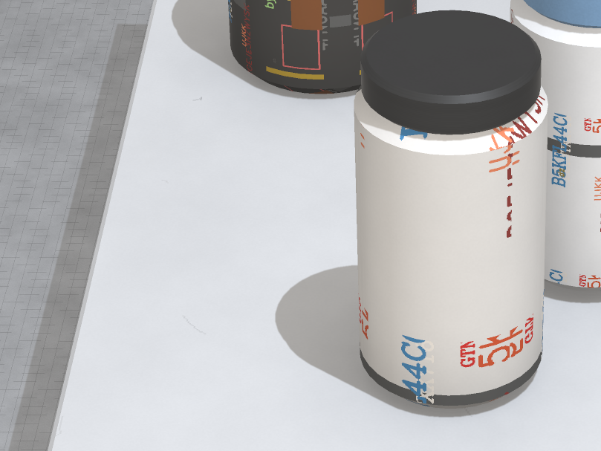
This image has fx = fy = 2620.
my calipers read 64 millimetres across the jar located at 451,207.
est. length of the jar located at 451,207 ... 138 millimetres
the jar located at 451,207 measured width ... 64 millimetres
